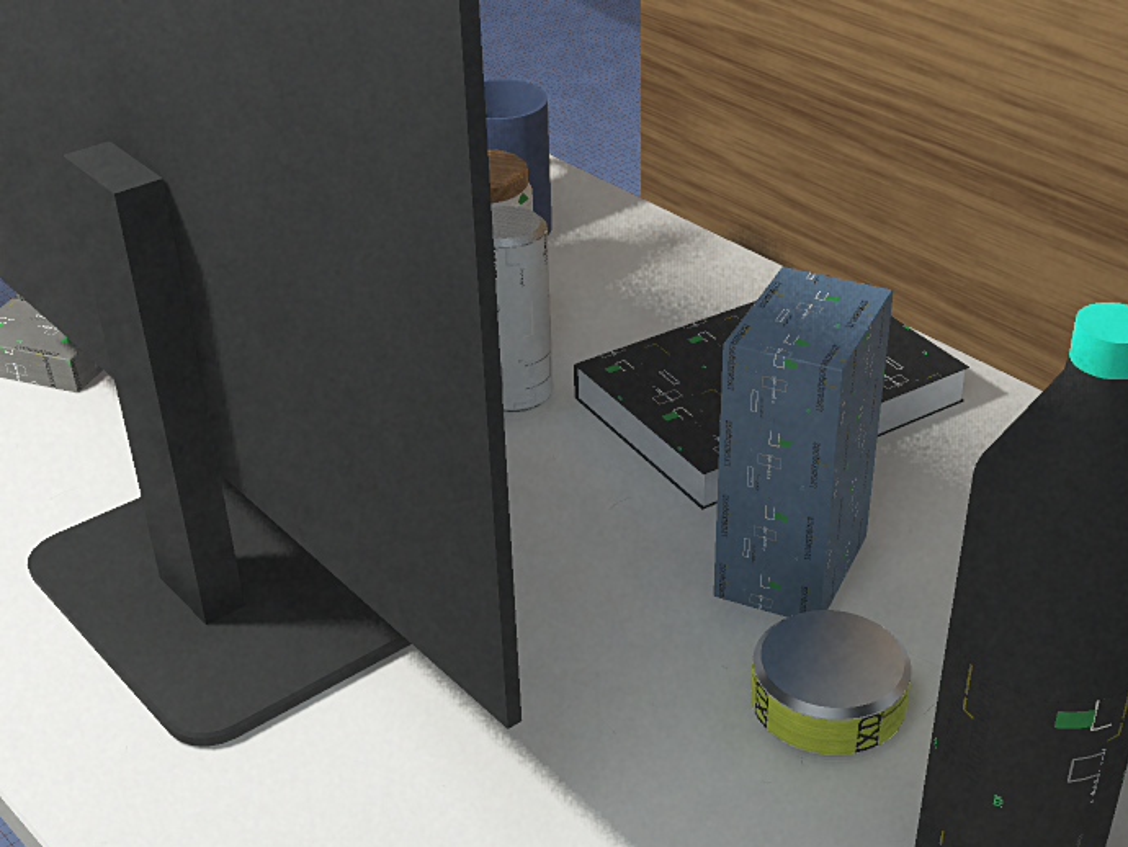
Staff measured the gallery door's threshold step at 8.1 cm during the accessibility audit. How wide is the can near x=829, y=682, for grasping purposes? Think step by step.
Depth: about 85.0 cm
Edges: (753, 677), (908, 687)
Span in pixels = sqrt((908 - 753)^2 + (687 - 677)^2) = 155 px
Focal length: about 1610 px
Real span = depth * span in pixels / focal length = 85.0 * 155 / 1610 = 8.2 cm
